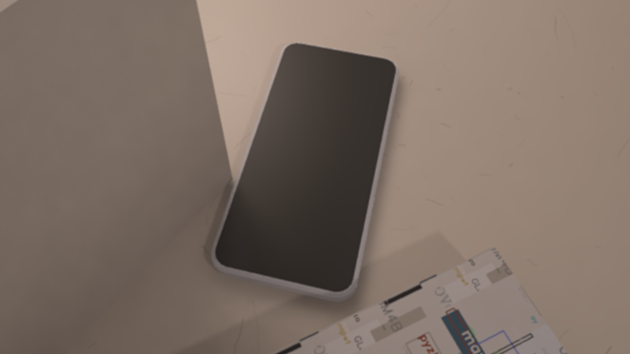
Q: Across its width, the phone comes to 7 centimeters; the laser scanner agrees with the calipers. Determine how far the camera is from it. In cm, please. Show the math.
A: Physical size: about 7.0 cm (from the question)
Endpoints: (243, 156), (377, 183)
Size in the image = sqrt((377 - 243)^2 + (183 - 156)^2) = 137 px
Focal length: about 630 px
Depth = focal length * physical size / size in the image = 630 * 7.0 / 137 = 32.2 cm
